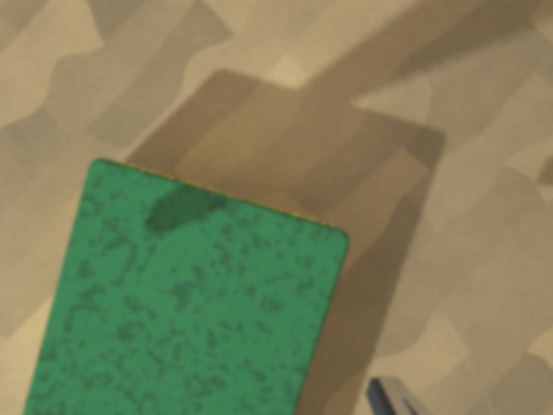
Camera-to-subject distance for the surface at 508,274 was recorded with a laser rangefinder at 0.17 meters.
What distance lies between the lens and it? 0.17 meters
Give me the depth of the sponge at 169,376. 0.135 meters
